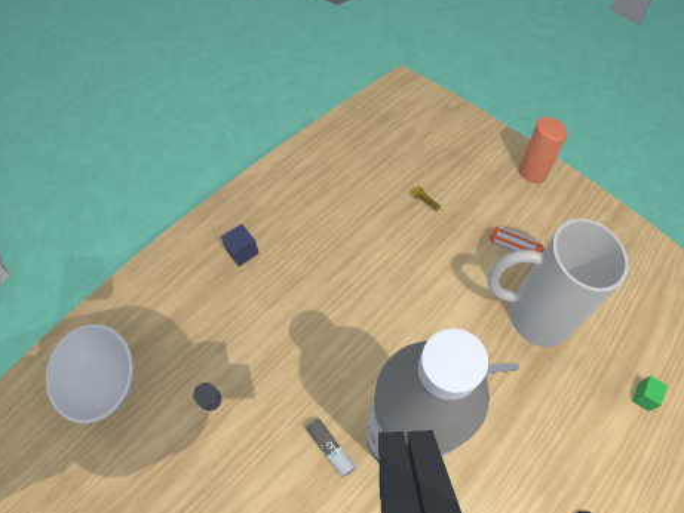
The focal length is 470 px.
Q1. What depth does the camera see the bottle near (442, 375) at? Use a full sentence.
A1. The bottle near (442, 375) is at a depth of 0.195 m.

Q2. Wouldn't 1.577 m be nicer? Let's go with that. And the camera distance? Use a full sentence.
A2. The bottle near (442, 375) sits 0.195 m from the camera.

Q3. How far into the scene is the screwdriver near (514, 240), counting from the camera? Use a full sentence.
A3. The screwdriver near (514, 240) sits 0.445 m from the camera.

